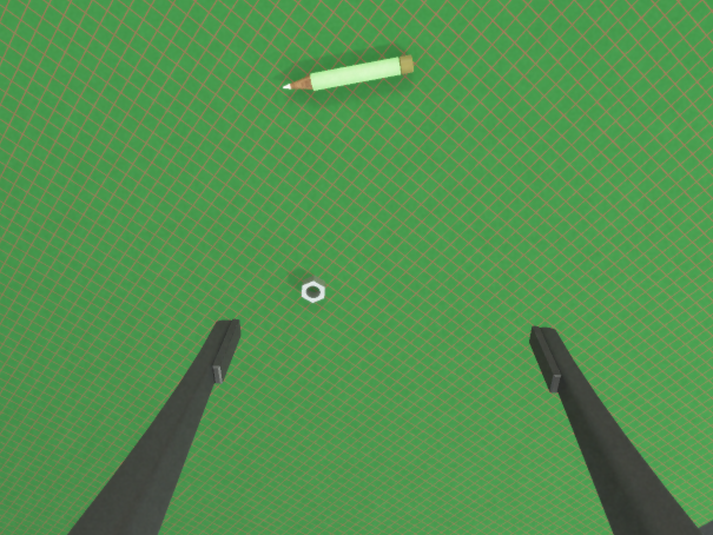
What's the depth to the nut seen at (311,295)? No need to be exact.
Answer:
47 cm
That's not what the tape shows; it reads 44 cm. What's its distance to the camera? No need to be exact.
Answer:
44 cm
